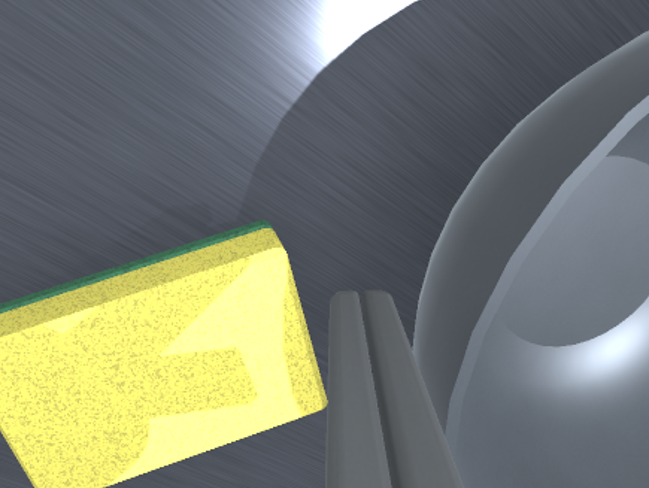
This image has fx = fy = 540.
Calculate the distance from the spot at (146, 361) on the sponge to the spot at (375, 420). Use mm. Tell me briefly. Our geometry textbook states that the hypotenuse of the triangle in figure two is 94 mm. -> Looks like 80 mm.
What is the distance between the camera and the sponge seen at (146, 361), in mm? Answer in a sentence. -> I'd estimate 148 mm.
